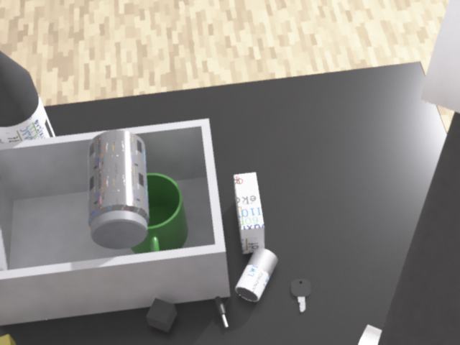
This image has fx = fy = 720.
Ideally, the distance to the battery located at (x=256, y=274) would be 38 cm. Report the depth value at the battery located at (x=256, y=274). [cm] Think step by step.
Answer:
True span ≈ 3.2 cm
Opposite edges: (245, 269), (268, 280)
Apparent span = √((268 − 245)² + (280 − 269)²) = 25 px
Depth = focal length × true span / apparent span = 720 × 3.2 / 25 = 92.2 cm
